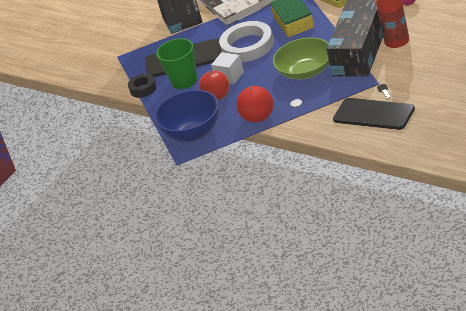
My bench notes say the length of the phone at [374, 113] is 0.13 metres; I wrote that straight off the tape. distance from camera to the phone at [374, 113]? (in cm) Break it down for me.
Real size ≈ 13.0 cm (as stated)
Edge pixels: (337, 109), (410, 117)
Size in pixels = √((410 - 337)² + (117 - 109)²) = 73 px
Focal length ≈ 1630 px
Distance = focal length · real size / size in pixels = 1630 · 13.0 / 73 = 290.3 cm
